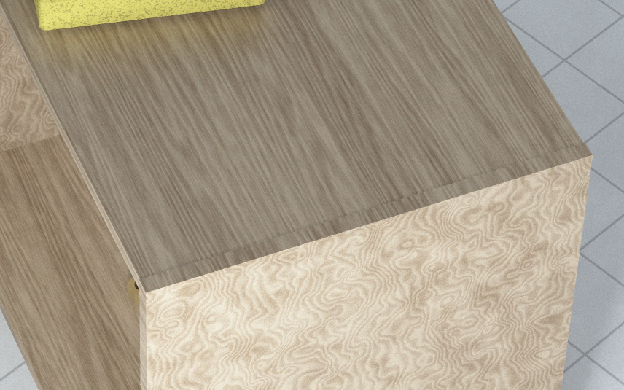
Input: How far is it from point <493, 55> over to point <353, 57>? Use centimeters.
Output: 7
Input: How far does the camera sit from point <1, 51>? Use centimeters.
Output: 195
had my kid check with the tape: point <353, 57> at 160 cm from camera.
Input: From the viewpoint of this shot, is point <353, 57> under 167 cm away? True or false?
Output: True.
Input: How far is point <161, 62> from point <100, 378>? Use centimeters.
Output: 25
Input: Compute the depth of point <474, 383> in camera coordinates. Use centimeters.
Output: 166
